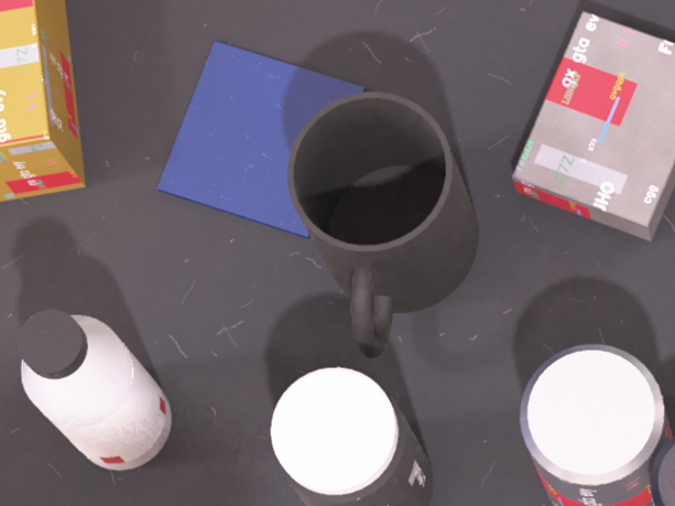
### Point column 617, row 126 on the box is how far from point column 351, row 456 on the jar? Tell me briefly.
Approximately 0.24 m.

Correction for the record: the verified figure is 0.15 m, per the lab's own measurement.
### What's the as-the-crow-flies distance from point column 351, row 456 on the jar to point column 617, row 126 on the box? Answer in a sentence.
It comes to 0.15 m.

